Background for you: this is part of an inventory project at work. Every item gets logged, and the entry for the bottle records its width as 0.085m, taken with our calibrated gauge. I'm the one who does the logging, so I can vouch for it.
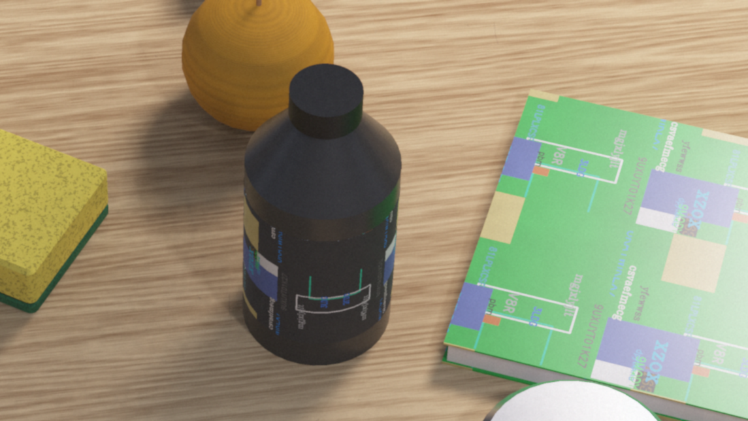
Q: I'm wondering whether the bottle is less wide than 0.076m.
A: No
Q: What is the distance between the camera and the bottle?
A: The camera is 1.43m from the bottle.
